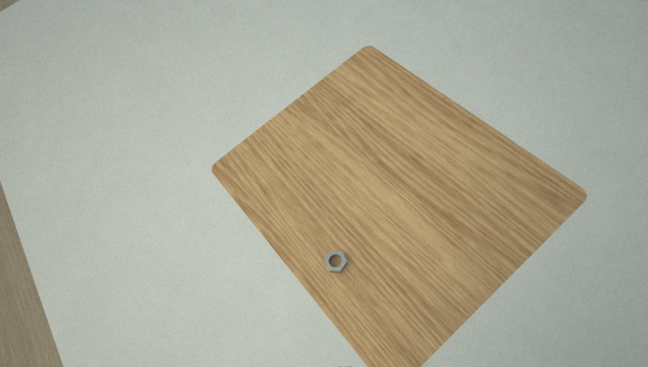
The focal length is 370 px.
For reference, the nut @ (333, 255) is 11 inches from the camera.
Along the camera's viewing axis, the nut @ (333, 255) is 11 inches out.
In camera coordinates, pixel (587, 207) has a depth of 11 inches.
